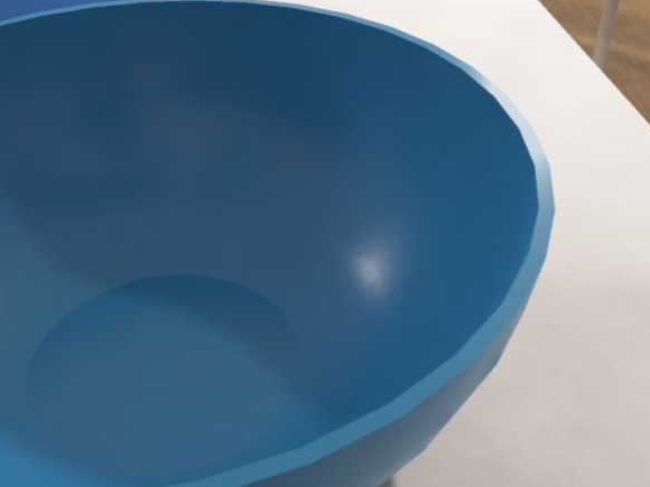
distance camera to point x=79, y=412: 20.1 cm
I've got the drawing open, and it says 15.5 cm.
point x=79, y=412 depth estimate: 15.5 cm
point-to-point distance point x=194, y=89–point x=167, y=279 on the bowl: 4.5 cm
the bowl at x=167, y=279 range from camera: 18.5 cm
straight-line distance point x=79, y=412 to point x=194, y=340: 2.7 cm
